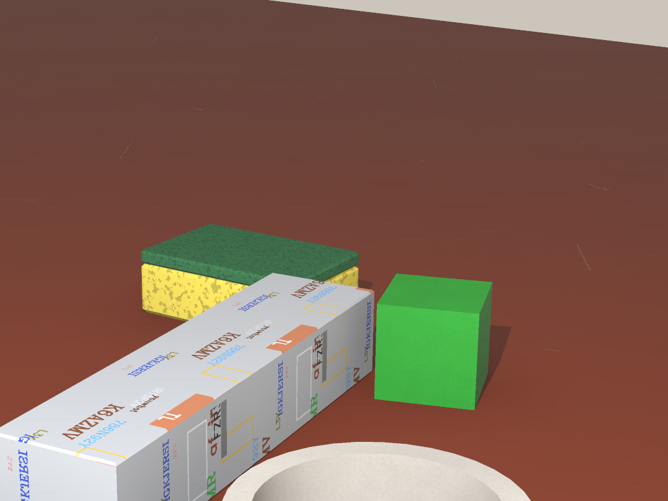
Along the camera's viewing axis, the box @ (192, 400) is 0.456 m out.
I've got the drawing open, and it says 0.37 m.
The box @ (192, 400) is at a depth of 0.37 m.
